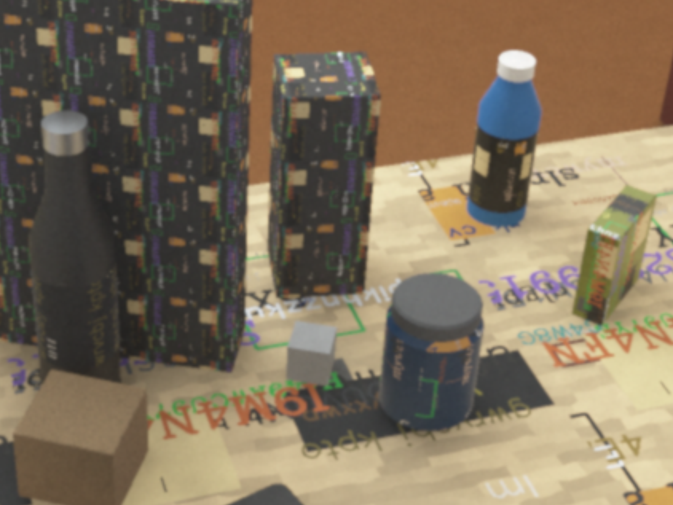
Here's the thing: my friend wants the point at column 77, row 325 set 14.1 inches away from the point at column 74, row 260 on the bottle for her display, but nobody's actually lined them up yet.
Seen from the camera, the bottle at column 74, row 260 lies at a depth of 38.2 inches.
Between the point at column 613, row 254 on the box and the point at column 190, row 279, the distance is 13.1 inches.
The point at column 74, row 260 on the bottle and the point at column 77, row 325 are 2.3 inches apart.
